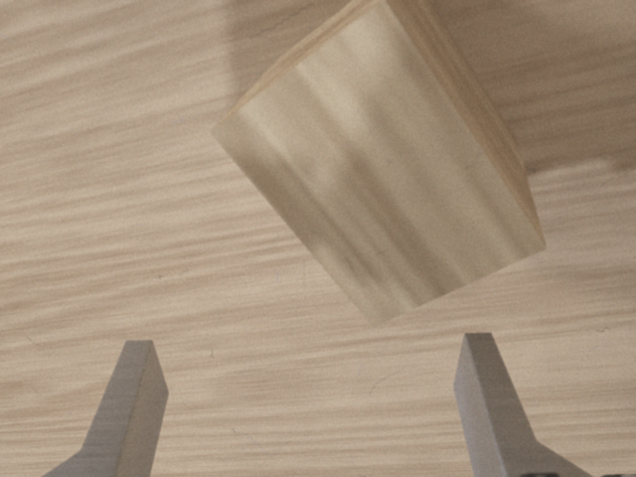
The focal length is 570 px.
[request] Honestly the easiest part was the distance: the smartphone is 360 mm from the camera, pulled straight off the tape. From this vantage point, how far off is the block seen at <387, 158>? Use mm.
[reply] 112 mm
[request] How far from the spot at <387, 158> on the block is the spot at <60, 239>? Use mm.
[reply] 155 mm
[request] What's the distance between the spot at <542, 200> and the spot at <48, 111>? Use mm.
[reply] 161 mm
